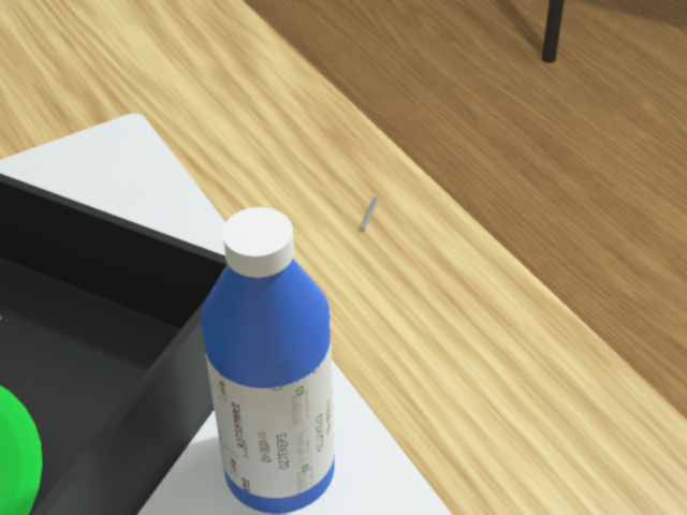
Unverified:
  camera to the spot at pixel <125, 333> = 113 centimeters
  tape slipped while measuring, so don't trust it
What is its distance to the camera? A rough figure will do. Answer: 68 centimeters.
